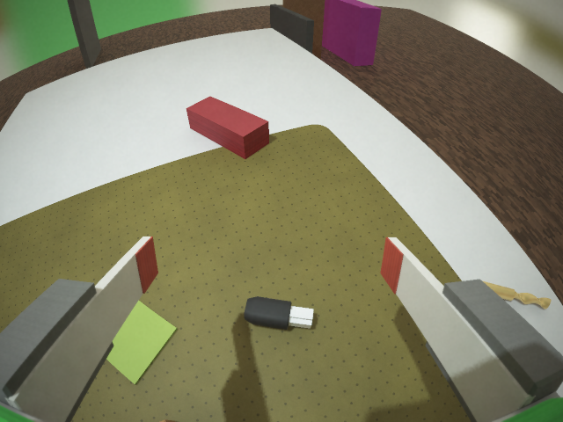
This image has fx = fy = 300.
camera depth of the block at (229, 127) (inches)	11.5
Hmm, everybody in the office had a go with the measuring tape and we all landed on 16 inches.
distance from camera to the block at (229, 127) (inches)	16
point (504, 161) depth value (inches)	74.9
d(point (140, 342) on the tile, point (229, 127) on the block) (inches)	11.8
